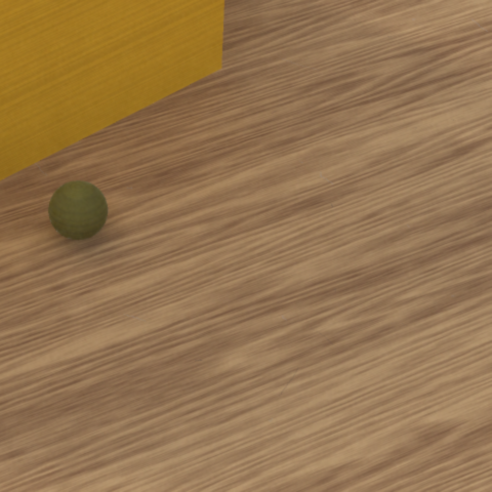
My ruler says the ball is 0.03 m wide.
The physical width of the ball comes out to 0.03 m.
